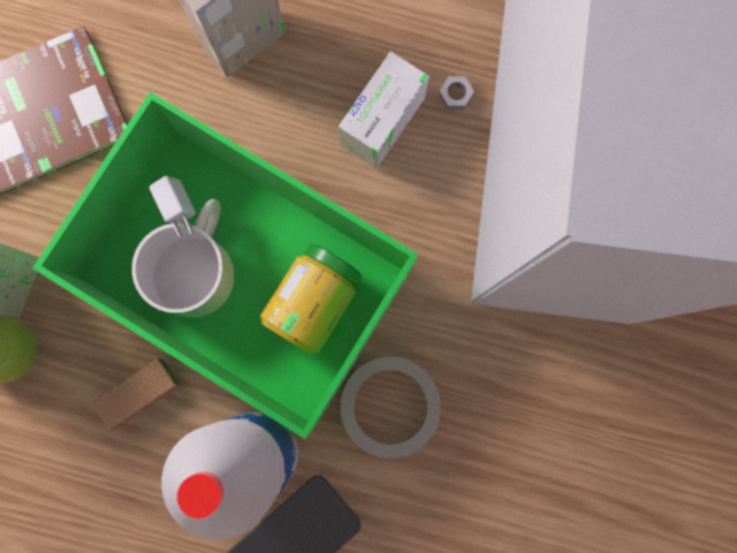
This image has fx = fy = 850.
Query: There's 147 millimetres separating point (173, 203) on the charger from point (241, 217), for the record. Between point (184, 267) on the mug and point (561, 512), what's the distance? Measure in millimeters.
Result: I get 593 millimetres.
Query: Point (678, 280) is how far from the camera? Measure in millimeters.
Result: Depth: 715 millimetres.
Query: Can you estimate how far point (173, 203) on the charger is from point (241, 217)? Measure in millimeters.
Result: According to the information above, 147 millimetres.
